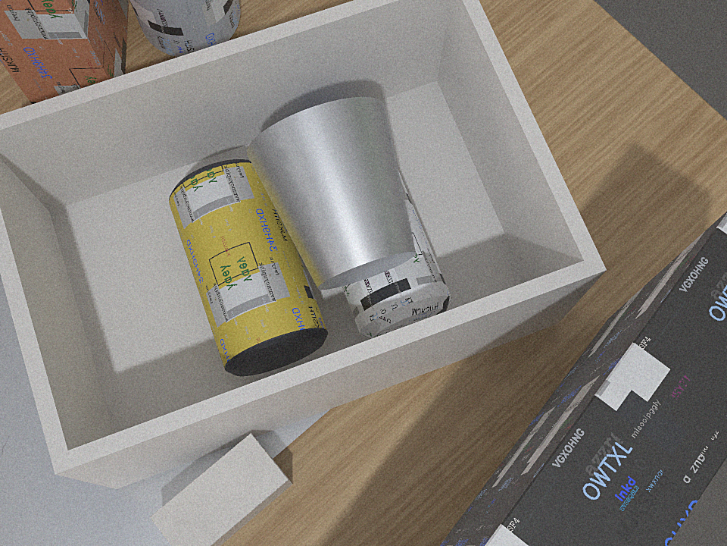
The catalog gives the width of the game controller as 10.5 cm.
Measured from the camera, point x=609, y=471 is 36.5 cm away.
